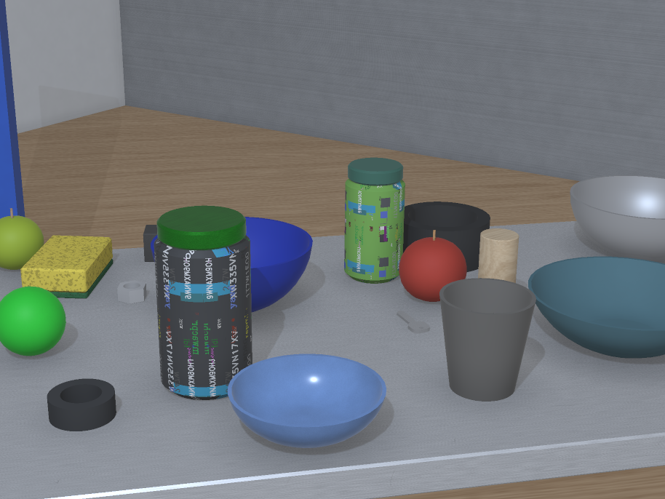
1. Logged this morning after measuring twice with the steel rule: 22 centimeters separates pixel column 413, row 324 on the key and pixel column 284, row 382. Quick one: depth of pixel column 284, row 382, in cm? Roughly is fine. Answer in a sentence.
The camera is 103 centimeters from pixel column 284, row 382.
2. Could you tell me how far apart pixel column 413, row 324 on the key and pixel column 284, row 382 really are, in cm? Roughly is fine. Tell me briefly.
22 centimeters, as you mentioned.
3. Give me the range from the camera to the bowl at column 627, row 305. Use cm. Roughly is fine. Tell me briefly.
123 centimeters.
